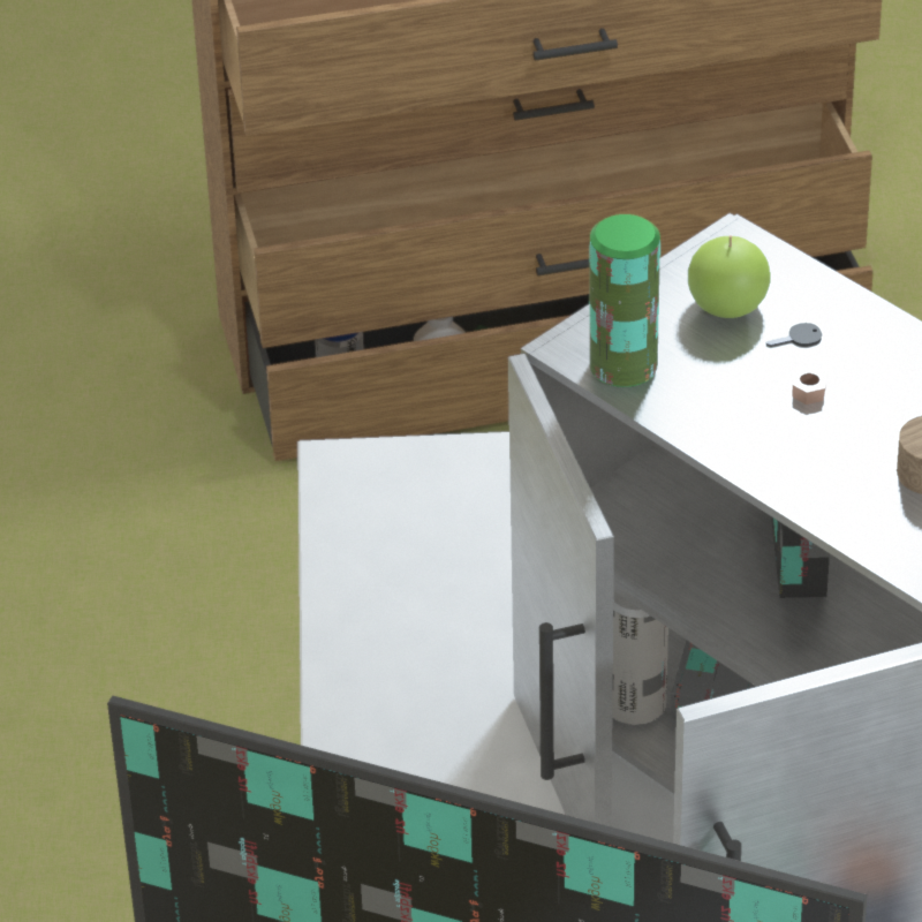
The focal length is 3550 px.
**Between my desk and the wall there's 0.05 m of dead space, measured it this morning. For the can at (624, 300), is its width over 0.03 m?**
yes

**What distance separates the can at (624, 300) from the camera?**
2.68 m

